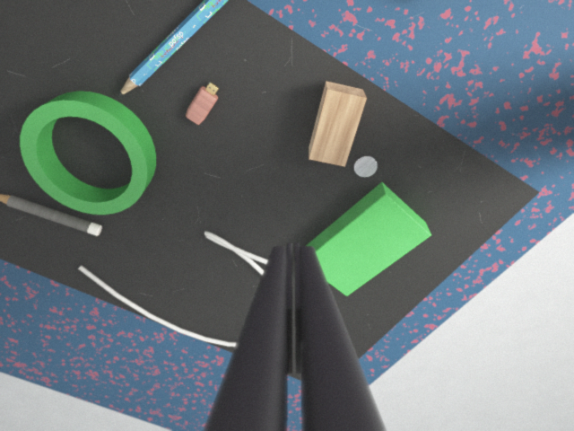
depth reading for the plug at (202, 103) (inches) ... 12.5
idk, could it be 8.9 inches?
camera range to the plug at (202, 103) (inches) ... 12.5
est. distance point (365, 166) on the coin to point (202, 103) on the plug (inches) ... 5.7
